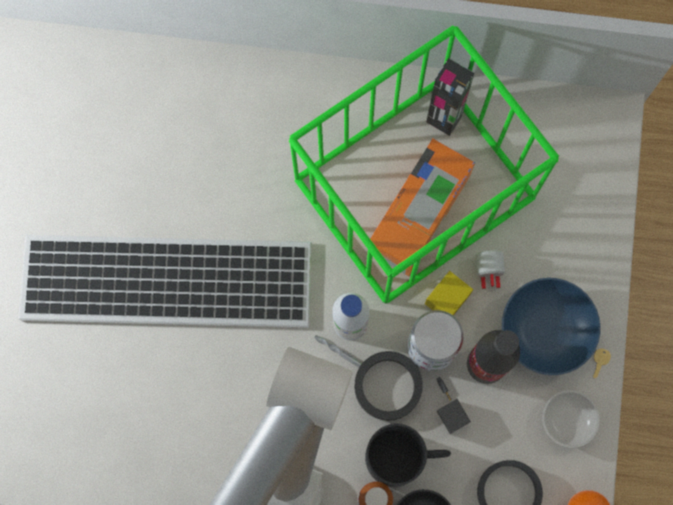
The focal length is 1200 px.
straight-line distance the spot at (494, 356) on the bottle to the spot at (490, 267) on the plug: 0.2 meters
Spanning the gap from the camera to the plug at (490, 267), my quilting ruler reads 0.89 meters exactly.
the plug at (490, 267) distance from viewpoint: 0.89 meters
